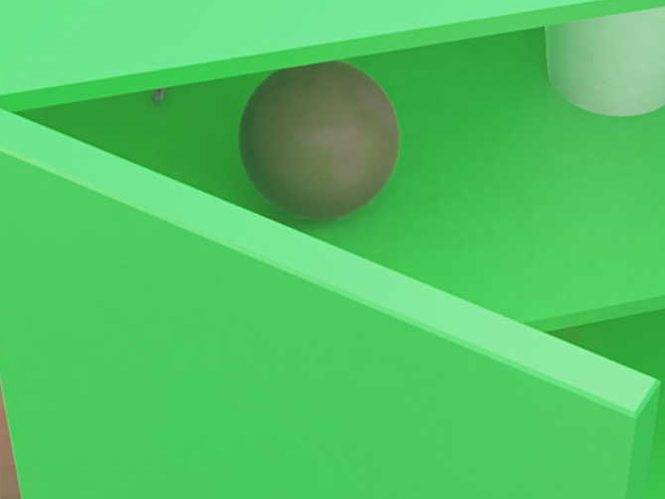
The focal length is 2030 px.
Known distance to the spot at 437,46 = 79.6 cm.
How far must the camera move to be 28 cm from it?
51.6 cm
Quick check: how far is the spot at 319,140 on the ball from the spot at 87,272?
~14.1 cm
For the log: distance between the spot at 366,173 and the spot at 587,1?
~12.5 cm
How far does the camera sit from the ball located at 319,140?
~68.4 cm
